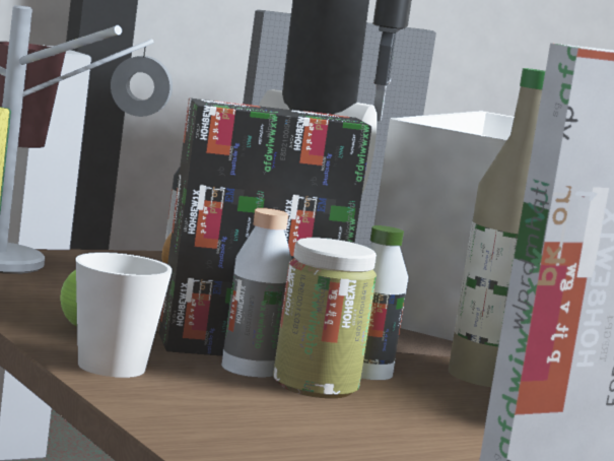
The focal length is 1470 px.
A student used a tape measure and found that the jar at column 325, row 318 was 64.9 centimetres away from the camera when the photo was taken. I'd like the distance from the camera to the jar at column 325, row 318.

64.9 centimetres

